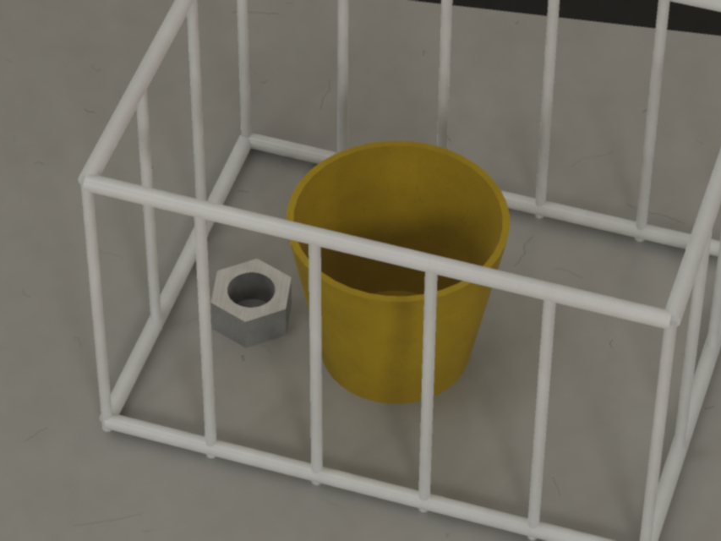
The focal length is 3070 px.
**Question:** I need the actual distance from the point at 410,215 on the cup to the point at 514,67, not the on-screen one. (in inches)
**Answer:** 6.1 inches

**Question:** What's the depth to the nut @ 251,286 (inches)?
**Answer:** 52.1 inches

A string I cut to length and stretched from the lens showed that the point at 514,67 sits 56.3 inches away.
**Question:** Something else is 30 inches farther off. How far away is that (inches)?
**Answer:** 86.3 inches

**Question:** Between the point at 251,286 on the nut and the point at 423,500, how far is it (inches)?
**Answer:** 5.4 inches

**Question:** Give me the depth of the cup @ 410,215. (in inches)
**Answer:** 51.3 inches

